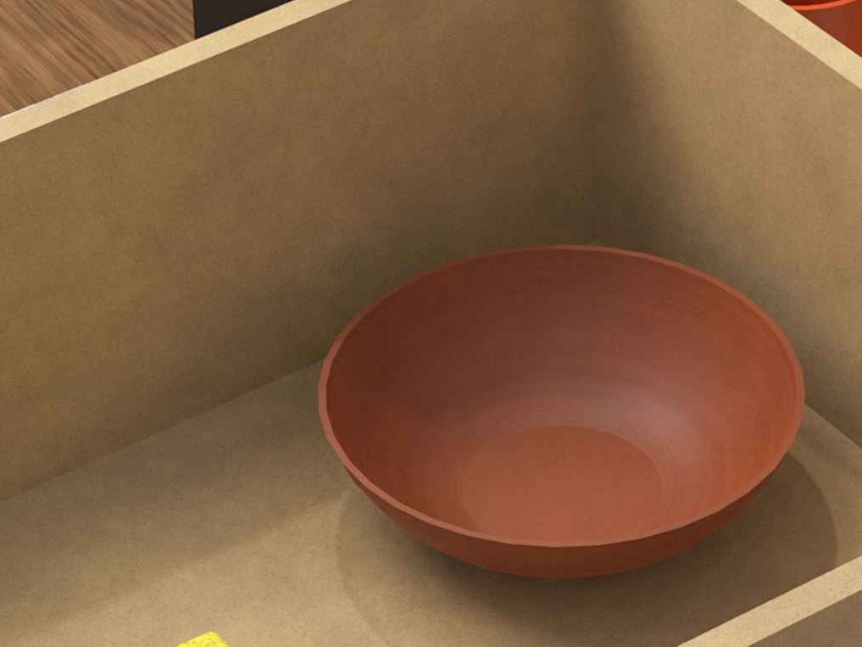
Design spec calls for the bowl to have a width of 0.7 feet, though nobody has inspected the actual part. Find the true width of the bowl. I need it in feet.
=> The bowl measures 0.6 feet across.
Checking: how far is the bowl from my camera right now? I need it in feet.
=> The bowl sits 6 feet from the camera.
